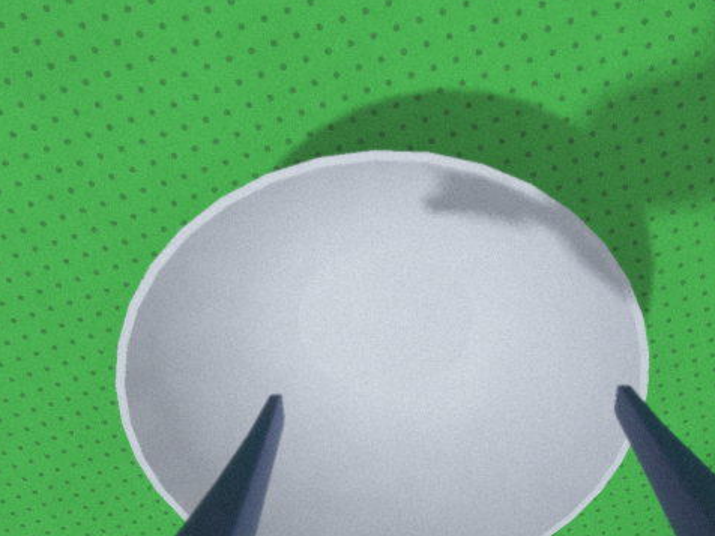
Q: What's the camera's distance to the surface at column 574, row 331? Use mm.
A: 235 millimetres
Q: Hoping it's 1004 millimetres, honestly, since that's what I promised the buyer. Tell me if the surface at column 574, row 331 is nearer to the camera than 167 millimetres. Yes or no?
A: no
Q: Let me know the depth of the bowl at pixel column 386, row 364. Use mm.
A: 279 millimetres
